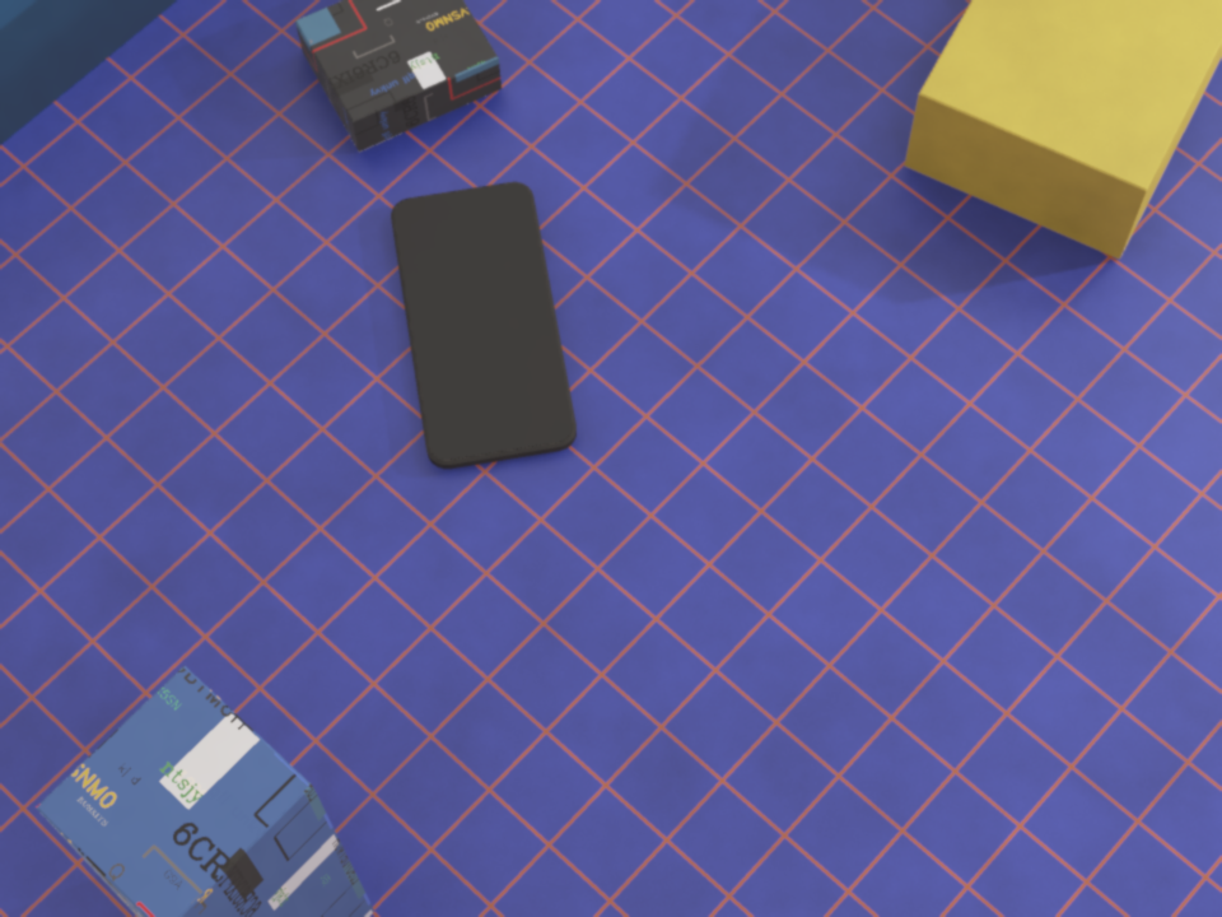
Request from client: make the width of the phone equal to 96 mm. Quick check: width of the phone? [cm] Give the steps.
Distance ≈ 107.0 cm
Edges: (409, 336), (553, 313)
Span in the image = √((553 - 409)² + (336 - 313)²) = 146 px
Focal length ≈ 2160 px
True span = distance × span in the image / focal length = 107.0 × 146 / 2160 = 7.2 cm
